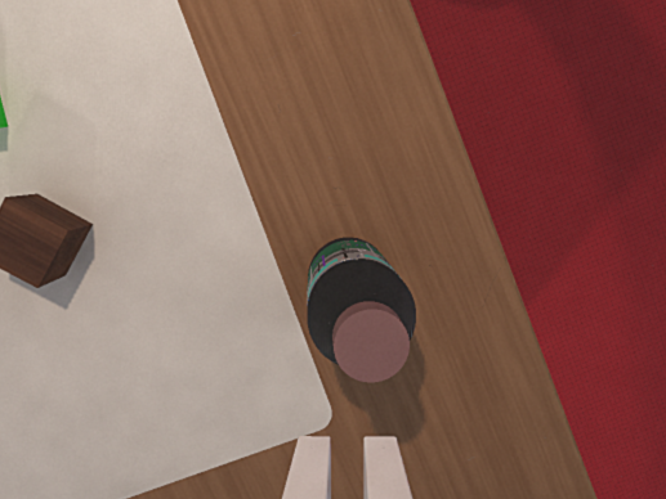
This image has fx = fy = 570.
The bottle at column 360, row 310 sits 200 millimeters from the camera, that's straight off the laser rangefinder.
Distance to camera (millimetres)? 200 millimeters
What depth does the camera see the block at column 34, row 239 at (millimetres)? around 283 millimeters
